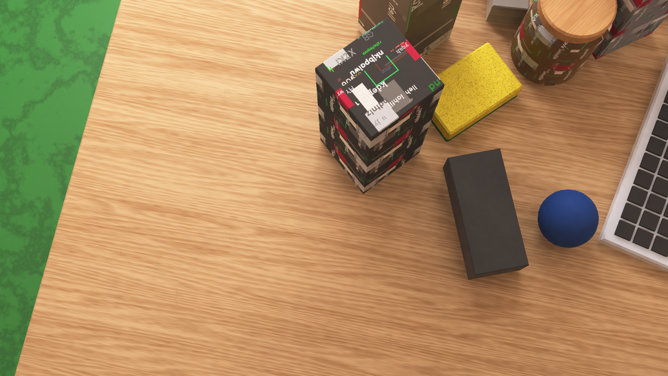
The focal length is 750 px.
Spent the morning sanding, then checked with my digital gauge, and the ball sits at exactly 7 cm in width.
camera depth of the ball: 88.5 cm
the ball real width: 7 cm
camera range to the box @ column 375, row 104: 73.9 cm
